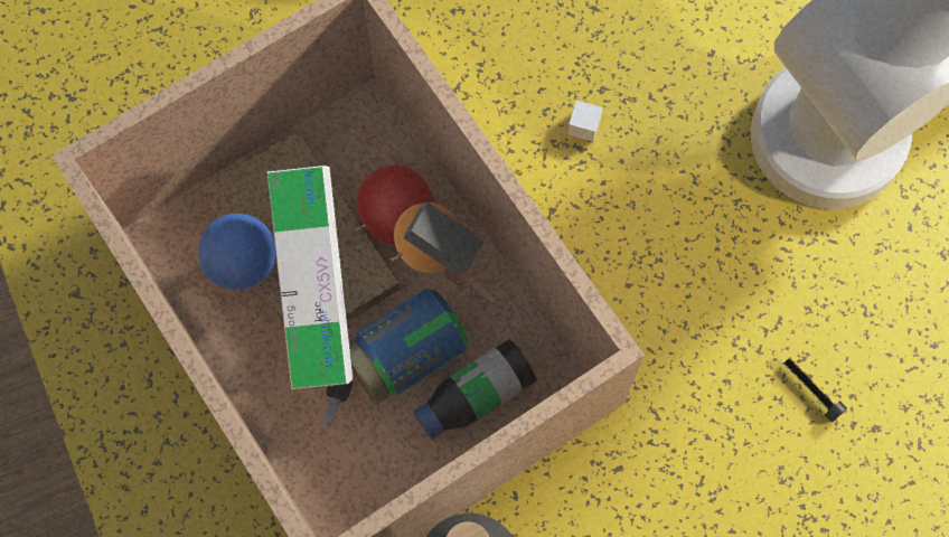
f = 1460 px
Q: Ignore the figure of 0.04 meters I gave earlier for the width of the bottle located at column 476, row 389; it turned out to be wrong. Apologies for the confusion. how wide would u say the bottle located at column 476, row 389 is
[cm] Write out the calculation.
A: Depth ≈ 125.1 cm
Opposite edges: (459, 370), (487, 413)
Span in the image = √((487 - 459)² + (413 - 370)²) = 51 px
Real span = depth · span in the image / focal length = 125.1 · 51 / 1460 = 4.4 cm
